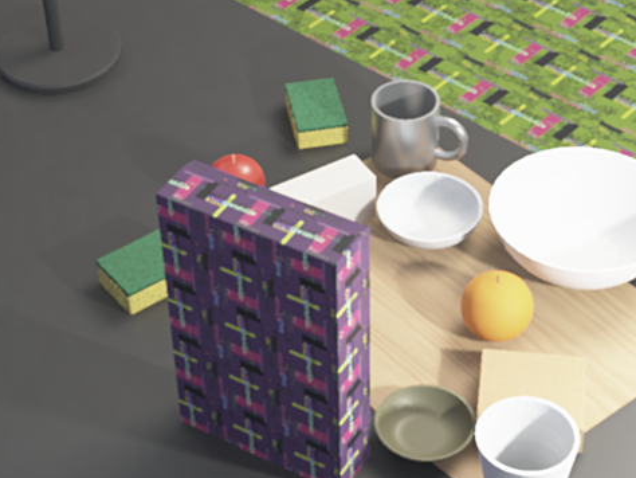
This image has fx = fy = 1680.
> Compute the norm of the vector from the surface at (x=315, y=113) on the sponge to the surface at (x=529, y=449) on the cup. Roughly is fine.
approx 0.5 m
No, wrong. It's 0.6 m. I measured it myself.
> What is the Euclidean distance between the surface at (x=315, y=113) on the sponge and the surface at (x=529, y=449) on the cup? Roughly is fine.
It comes to 0.6 m.
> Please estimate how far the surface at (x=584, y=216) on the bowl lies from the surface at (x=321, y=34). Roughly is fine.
2.2 m
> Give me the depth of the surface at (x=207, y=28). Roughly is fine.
2.3 m.
